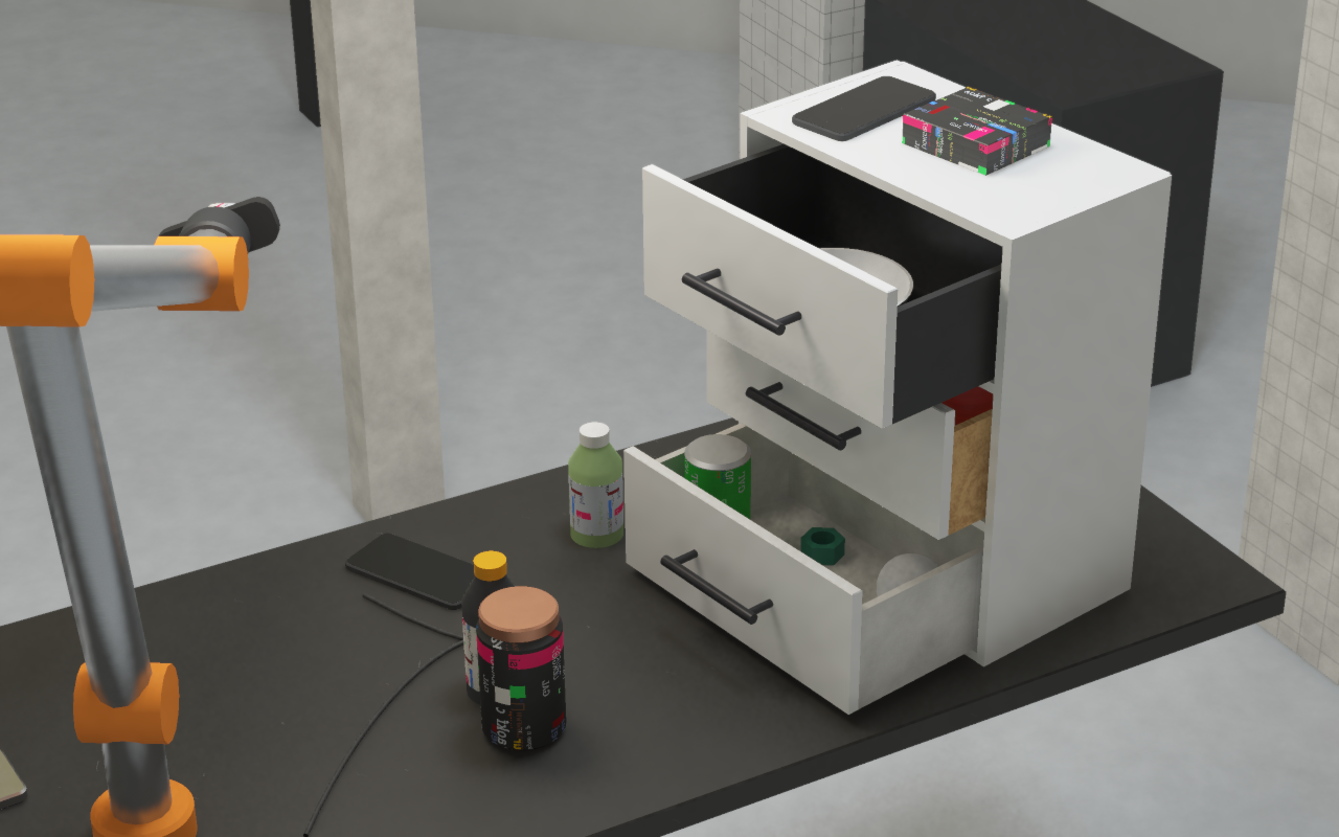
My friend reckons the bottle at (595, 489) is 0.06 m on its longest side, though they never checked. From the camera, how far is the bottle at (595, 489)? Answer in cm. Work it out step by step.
True size ~ 13.2 cm
Endpoints: (593, 423), (597, 547)
Apparent size = sqrt((597 - 593)**2 + (547 - 423)**2) = 124 px
Focal length ~ 2520 px
Distance from the camera = focal length * true size / apparent size = 2520 * 13.2 / 124 = 268.3 cm
